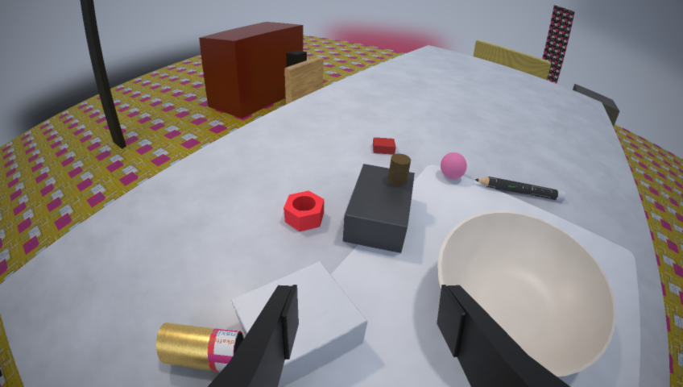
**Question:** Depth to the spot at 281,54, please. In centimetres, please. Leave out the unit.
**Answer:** 266.4

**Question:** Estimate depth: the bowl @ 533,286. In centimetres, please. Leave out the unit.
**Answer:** 27.7

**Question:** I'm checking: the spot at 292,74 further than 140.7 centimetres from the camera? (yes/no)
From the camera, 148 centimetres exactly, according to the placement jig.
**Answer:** yes

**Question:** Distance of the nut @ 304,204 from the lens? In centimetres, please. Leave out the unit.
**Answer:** 38.3

